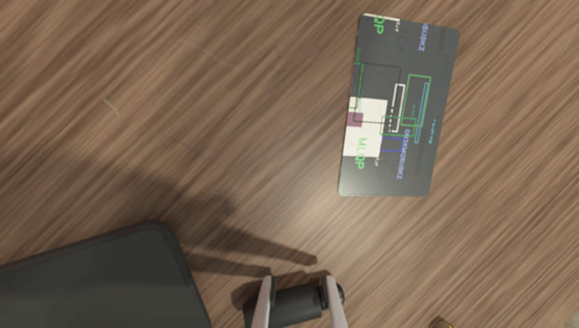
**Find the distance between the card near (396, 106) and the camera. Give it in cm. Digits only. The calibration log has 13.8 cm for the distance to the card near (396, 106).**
13.8

